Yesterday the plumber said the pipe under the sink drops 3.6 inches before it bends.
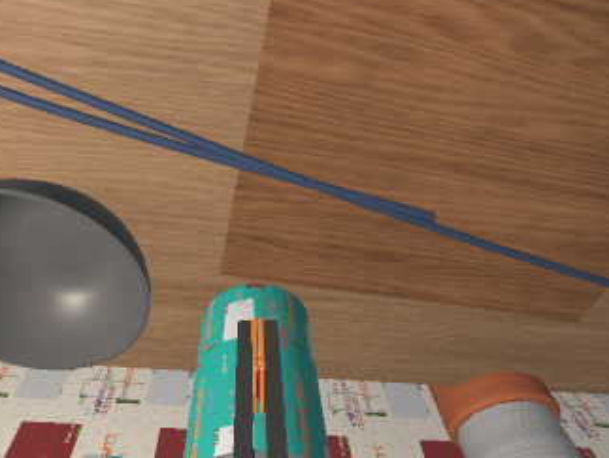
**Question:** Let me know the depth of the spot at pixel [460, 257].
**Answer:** 10.6 inches

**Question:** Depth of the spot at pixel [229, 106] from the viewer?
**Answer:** 7.5 inches

